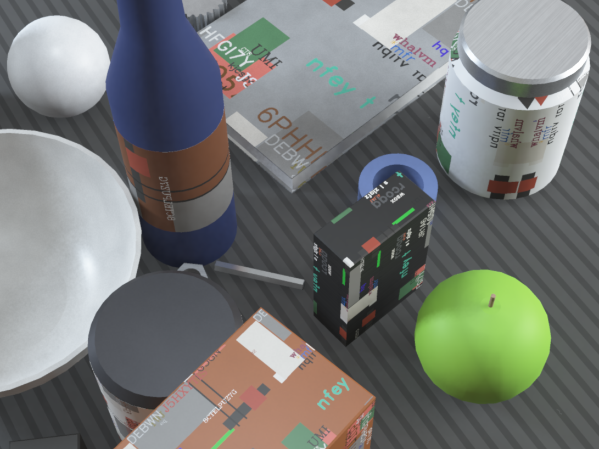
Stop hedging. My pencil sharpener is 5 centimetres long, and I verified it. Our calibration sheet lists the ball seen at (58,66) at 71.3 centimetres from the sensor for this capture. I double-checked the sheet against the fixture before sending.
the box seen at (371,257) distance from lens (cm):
59.1
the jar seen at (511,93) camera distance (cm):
63.1
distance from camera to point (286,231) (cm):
71
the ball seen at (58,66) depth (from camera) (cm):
71.3
